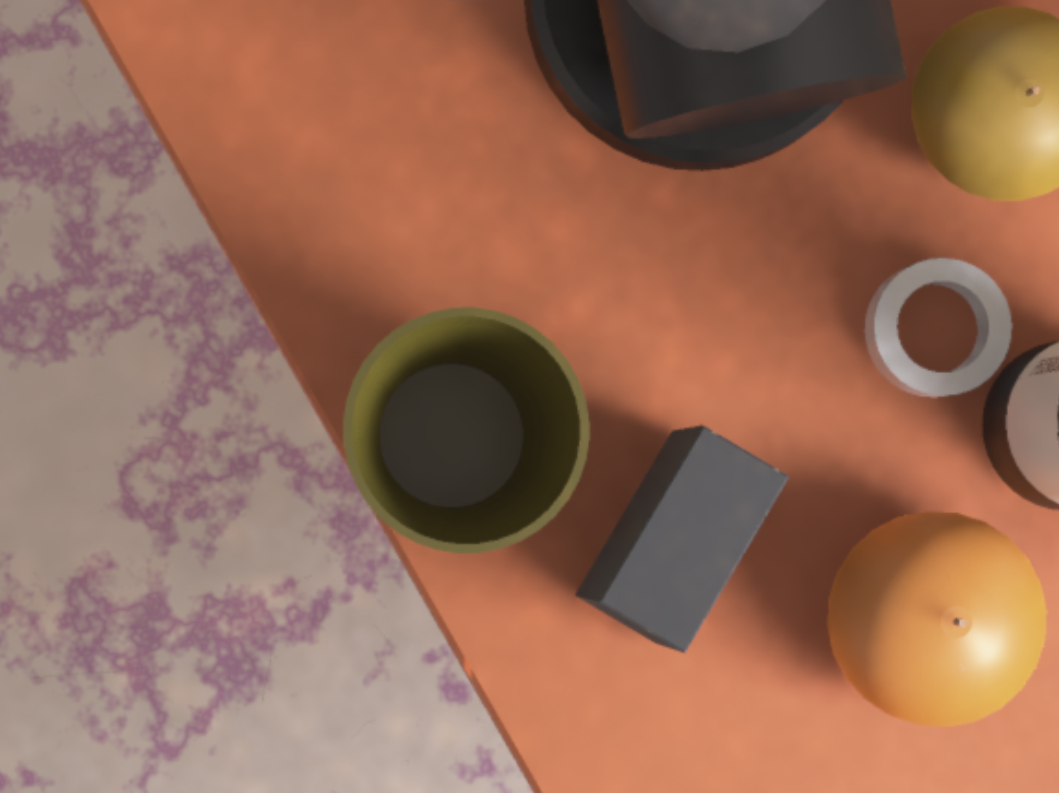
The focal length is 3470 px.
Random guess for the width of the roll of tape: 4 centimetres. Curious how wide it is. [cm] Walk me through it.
Distance from the camera ≈ 120.3 cm
Edges: (866, 327), (1010, 327)
Size in pixels = 1010 - 866 = 144 px
Real size = distance from the camera × size in pixels / focal length = 120.3 × 144 / 3470 = 5.0 cm
